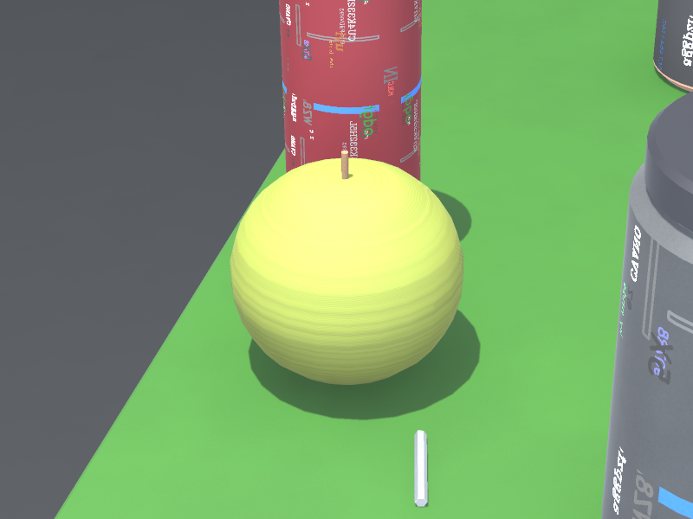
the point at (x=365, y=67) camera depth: 24.2 inches
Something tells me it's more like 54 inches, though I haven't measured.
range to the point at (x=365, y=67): 24.2 inches
